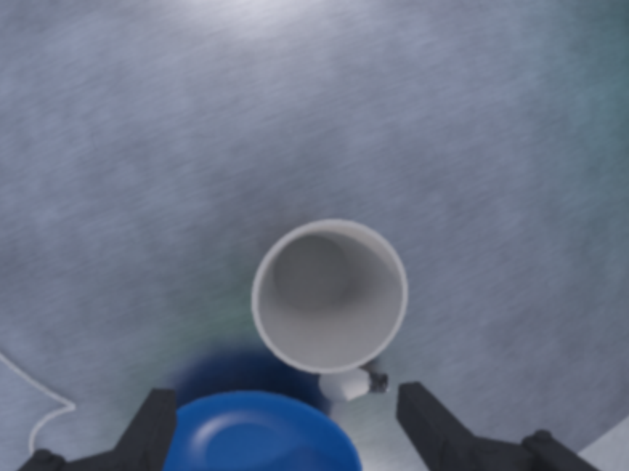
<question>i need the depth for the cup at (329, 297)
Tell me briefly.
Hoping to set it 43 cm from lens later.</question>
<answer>Its depth is about 33 cm.</answer>
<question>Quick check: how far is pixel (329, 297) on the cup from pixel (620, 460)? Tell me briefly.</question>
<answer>It comes to 214.7 cm.</answer>
